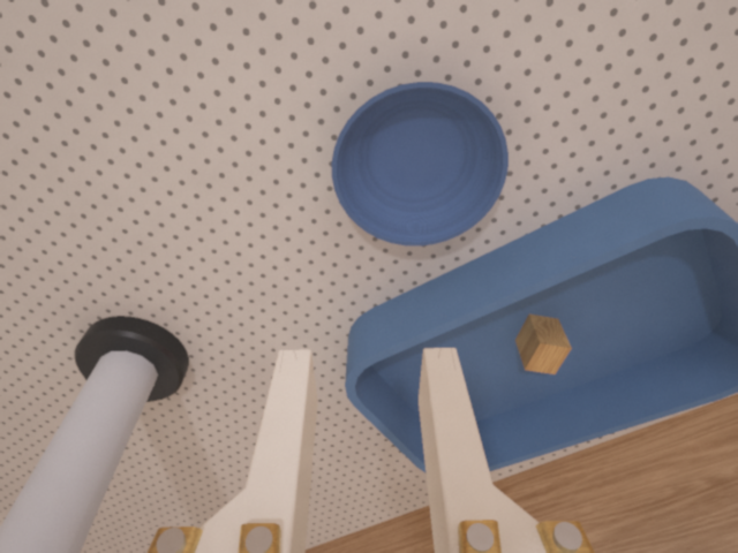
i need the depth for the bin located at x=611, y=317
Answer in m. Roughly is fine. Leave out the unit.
0.39

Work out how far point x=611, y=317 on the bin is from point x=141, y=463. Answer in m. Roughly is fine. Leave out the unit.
0.5

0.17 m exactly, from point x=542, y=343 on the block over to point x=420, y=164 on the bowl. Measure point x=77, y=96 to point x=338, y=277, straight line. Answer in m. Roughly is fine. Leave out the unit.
0.21

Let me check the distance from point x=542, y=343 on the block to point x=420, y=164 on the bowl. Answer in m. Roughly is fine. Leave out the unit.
0.17

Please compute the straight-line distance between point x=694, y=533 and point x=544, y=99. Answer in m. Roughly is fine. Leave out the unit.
0.51

